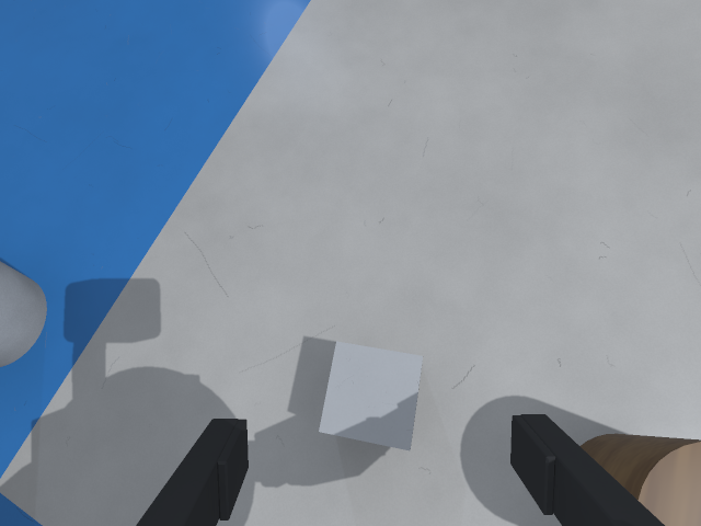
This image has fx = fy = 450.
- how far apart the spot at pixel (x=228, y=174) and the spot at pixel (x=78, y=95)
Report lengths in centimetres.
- 13.3 centimeters
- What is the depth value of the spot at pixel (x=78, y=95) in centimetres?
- 30.8 centimeters
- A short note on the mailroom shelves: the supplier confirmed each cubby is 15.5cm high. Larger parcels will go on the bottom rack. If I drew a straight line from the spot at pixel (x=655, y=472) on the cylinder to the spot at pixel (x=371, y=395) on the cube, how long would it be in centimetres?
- 9.6 centimeters
